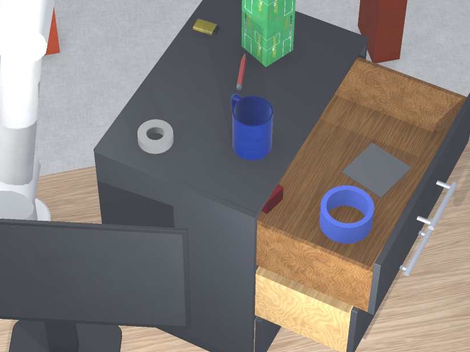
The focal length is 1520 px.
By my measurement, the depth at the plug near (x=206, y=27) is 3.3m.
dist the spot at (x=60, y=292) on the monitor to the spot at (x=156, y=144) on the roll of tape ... 0.41m.
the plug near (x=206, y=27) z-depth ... 3.3m.
